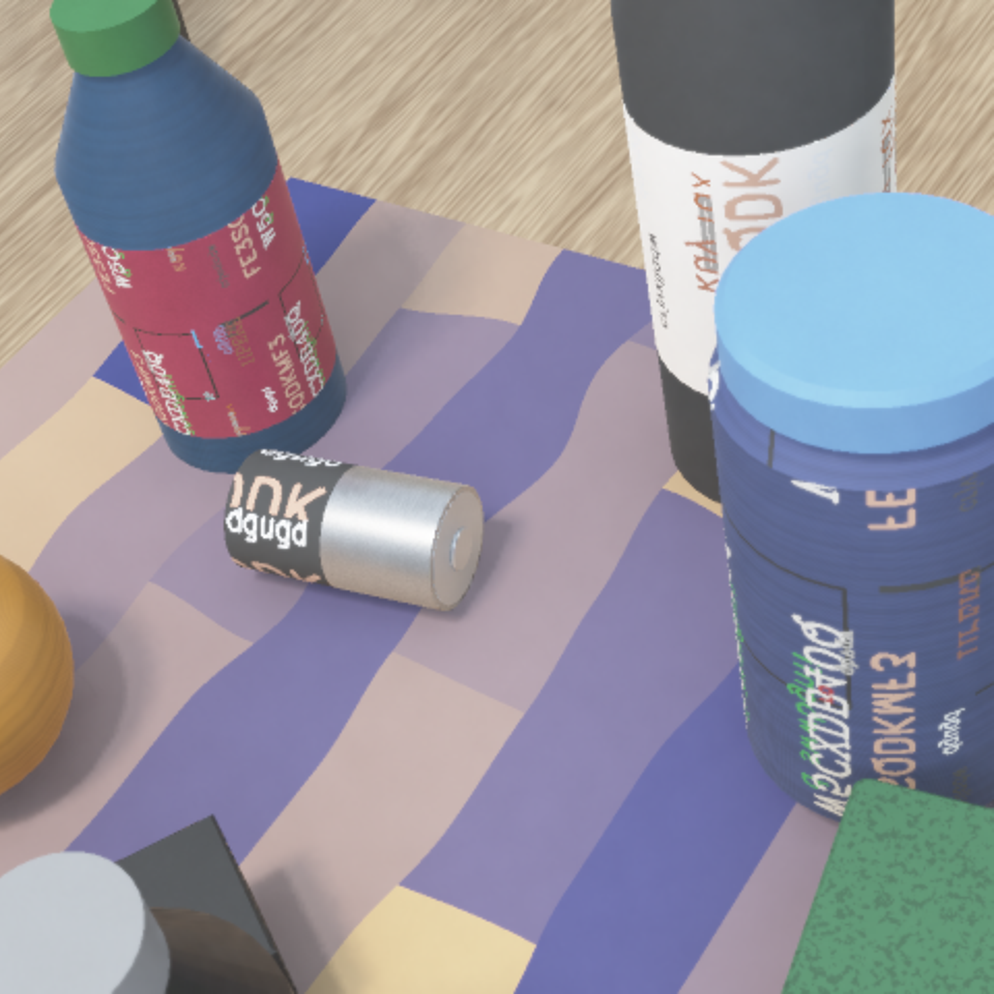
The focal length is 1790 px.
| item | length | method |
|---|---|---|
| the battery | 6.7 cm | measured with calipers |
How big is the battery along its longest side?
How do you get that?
True span = 6.7 cm, as given
No estimate is needed, so the answer is 6.7 cm.
